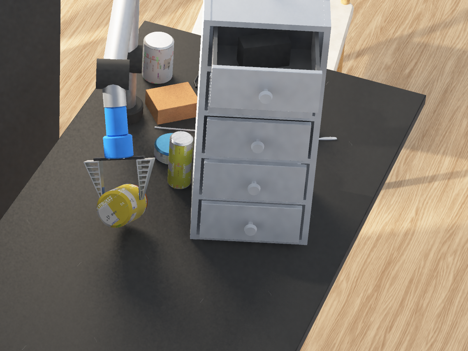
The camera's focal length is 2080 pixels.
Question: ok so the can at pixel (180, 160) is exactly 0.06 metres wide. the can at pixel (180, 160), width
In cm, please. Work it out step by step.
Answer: Physical span ≈ 6.0 cm (from the question)
No estimate is needed, so the answer is 6.0 cm.
